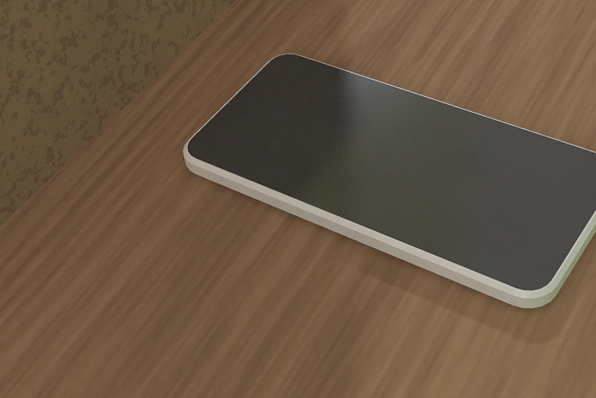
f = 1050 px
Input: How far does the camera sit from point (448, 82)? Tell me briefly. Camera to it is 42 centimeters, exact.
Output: From what you told me, 42 centimeters.
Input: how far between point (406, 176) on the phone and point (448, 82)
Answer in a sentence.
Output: It comes to 6.4 centimeters.
